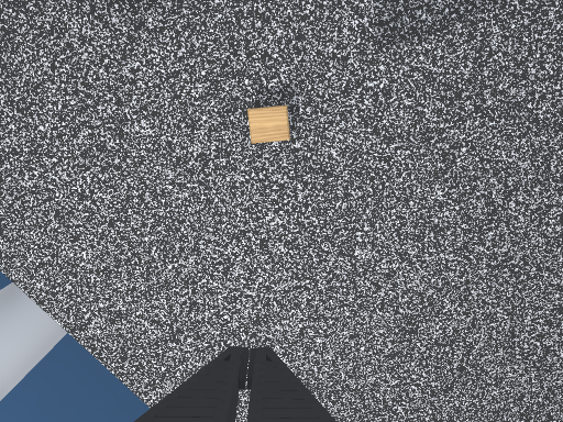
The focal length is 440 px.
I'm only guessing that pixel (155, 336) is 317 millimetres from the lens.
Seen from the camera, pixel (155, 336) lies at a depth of 383 millimetres.
